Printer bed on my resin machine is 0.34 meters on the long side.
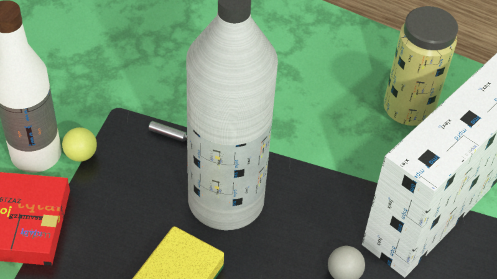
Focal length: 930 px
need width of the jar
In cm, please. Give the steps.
Depth ≈ 108.3 cm
Opposite edges: (394, 59), (447, 72)
Apparent size = √((447 − 394)² + (72 − 59)²) = 55 px
Actual size = depth × apparent size ÷ focal length = 108.3 × 55 ÷ 930 = 6.4 cm
